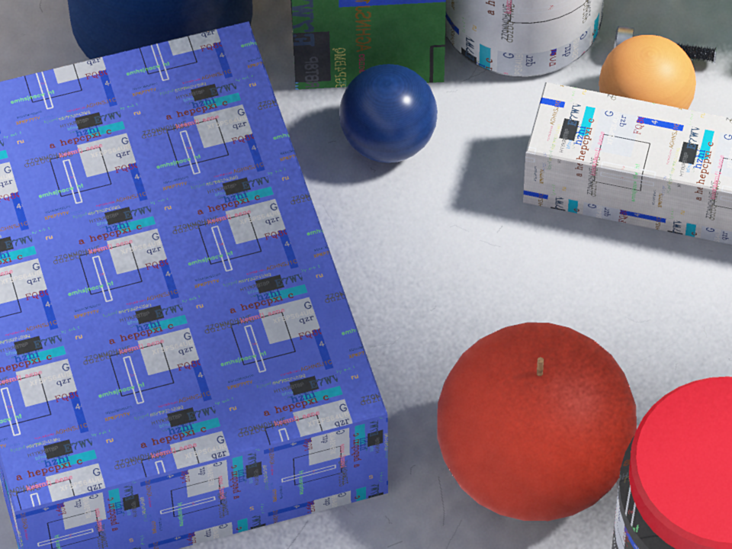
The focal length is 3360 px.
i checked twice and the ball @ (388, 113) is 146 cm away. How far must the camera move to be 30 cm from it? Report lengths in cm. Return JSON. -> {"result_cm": 116}
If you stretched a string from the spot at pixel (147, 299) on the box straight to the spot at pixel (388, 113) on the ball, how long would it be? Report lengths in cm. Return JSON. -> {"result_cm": 15}
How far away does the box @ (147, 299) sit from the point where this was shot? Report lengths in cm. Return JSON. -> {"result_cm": 138}
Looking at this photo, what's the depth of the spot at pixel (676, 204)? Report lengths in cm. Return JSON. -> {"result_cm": 145}
